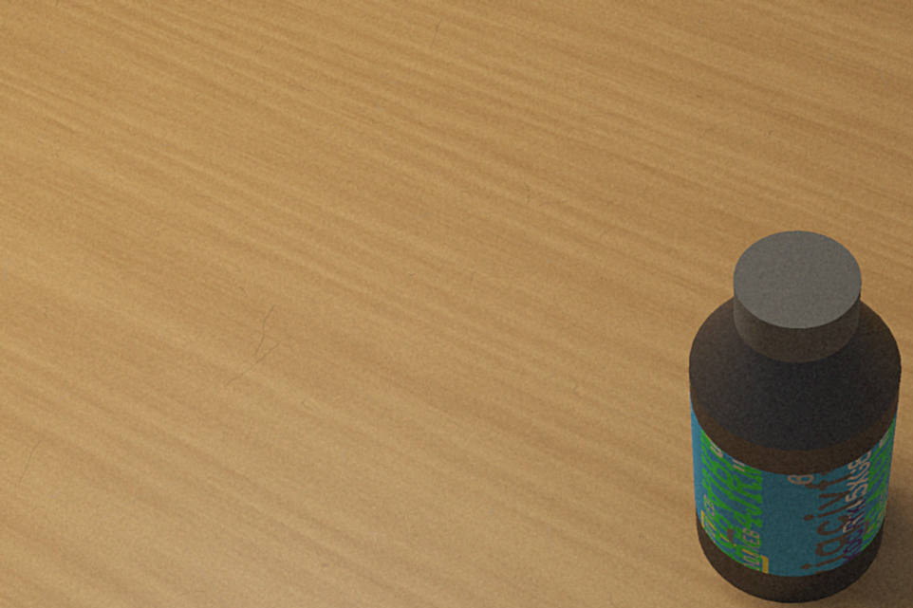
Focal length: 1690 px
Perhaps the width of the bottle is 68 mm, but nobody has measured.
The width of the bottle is 51 mm.
